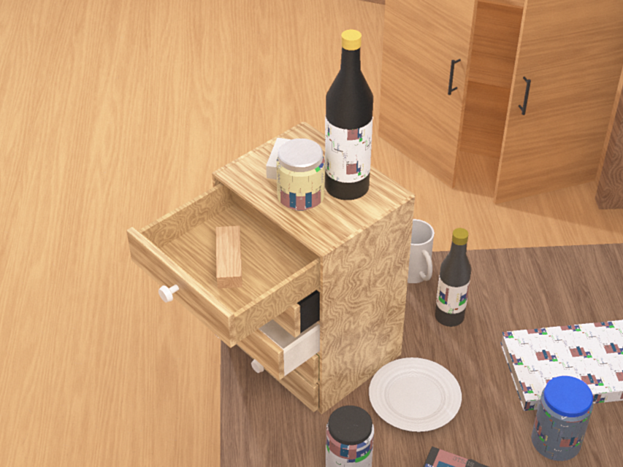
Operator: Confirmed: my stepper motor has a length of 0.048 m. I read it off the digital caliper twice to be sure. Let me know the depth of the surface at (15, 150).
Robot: Looks like 3.61 m.
